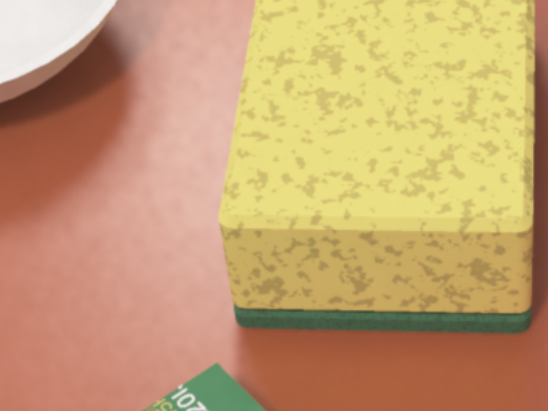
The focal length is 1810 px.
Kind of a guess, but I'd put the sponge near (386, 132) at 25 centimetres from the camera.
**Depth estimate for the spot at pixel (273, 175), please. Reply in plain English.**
Depth: 38.7 centimetres.

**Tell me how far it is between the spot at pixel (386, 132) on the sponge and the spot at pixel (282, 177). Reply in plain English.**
It comes to 2.5 centimetres.

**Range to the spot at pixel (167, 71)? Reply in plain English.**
That's 46.6 centimetres.

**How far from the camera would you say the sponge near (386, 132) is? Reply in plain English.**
Close to 39.3 centimetres.

